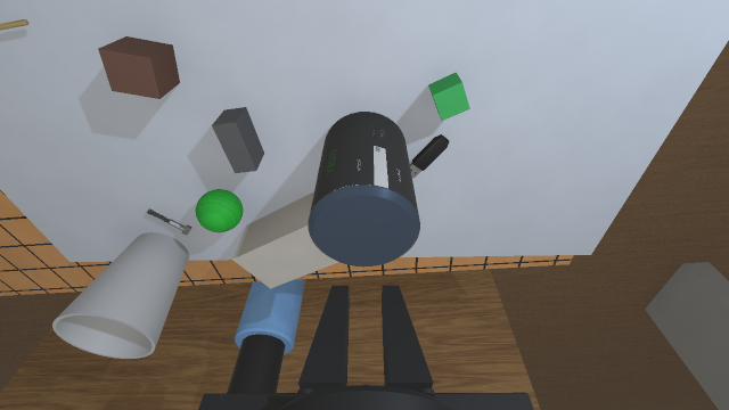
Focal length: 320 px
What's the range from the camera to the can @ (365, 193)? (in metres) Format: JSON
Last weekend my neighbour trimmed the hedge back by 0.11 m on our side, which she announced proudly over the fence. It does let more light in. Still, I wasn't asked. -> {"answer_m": 0.19}
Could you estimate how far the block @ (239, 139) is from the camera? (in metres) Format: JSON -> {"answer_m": 0.26}
